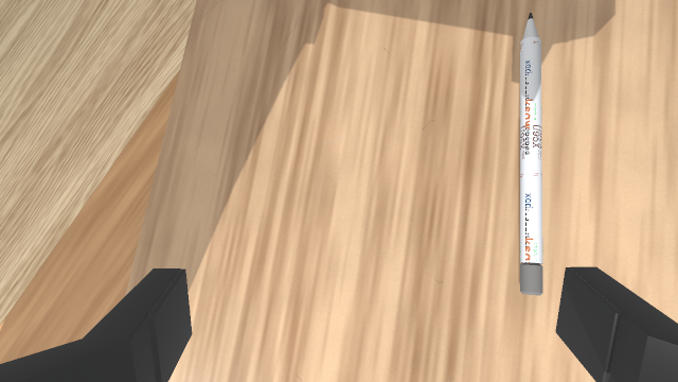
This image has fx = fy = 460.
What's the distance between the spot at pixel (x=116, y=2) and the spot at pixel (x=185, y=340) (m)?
1.595m
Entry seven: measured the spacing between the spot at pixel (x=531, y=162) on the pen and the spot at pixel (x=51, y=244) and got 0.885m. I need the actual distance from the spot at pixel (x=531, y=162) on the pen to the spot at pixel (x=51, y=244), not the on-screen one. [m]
0.885m
